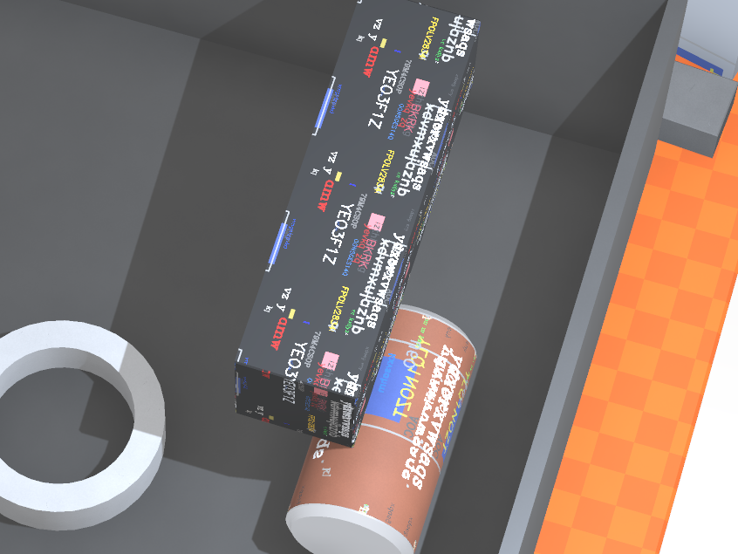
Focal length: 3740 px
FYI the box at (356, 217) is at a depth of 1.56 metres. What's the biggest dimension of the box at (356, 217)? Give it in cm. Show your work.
Distance from the camera = 156.0 cm (from the question)
Endpoints: (286, 428), (424, 4)
Span in pixels = √((424 − 286)² + (428 − 4)²) = 446 px
Physical span = distance from the camera × span in pixels / focal length = 156.0 × 446 / 3740 = 18.6 cm
